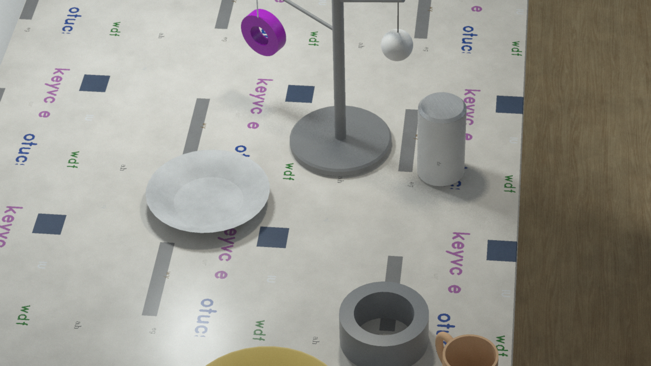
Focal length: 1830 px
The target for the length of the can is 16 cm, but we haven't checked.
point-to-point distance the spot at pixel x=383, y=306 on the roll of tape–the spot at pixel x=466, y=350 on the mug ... 15 cm
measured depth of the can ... 248 cm
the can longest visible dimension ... 13 cm
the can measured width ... 6 cm
